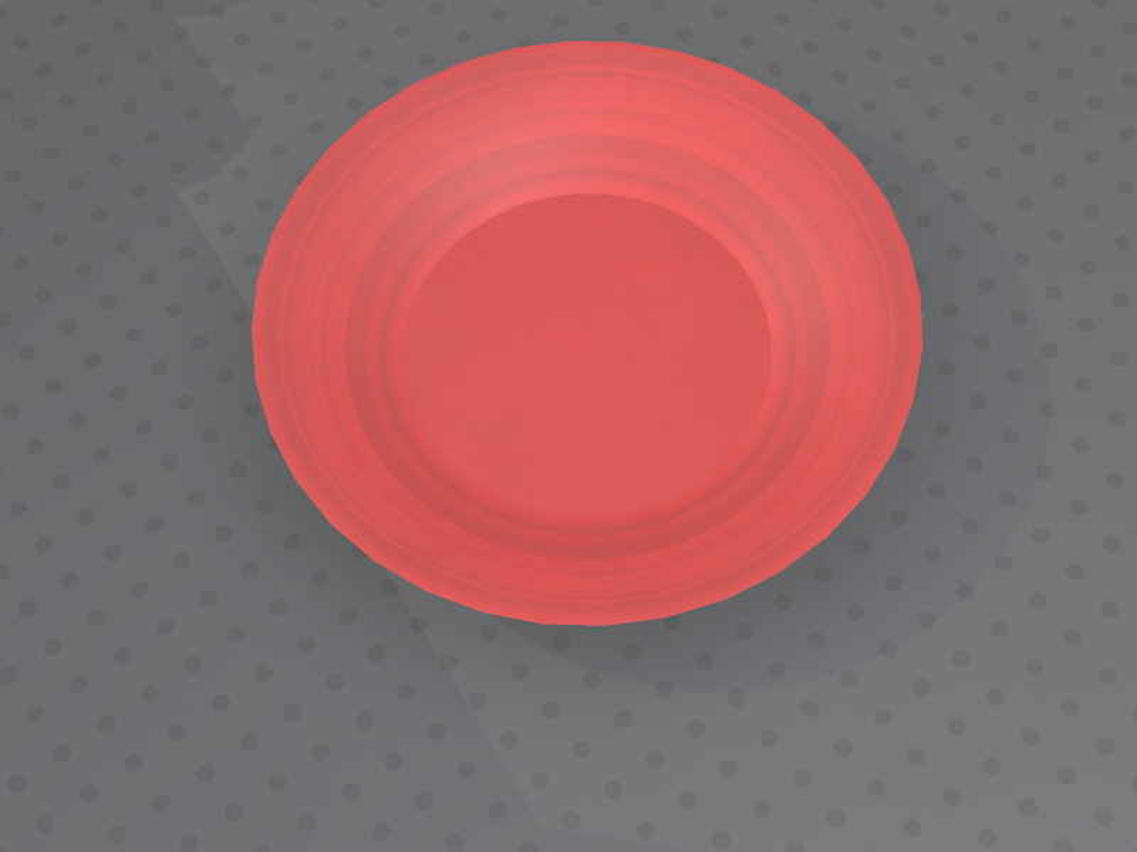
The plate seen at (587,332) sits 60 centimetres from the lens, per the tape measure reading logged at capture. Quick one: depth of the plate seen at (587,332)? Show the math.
Distance from the camera = 60.0 cm (from the question)
So the depth is 60.0 cm.
